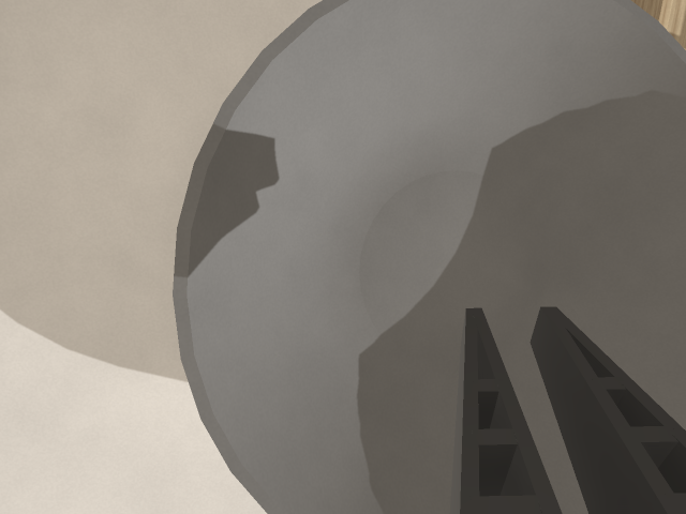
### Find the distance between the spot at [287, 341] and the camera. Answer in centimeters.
12.5 centimetres.

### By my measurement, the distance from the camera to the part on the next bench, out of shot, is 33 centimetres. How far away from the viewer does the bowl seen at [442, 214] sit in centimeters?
14.3 centimetres.

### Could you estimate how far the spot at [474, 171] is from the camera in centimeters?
14.4 centimetres.

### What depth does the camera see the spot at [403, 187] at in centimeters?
14.1 centimetres.

